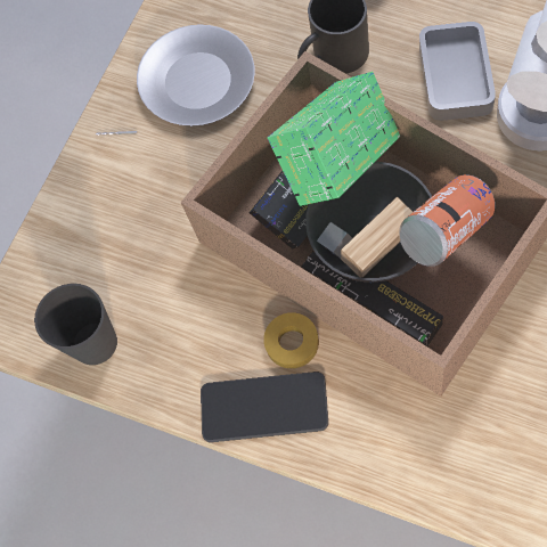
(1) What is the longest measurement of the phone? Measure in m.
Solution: close to 0.15m
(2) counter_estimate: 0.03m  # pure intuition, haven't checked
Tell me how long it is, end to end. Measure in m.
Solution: Estimated 0.15m.
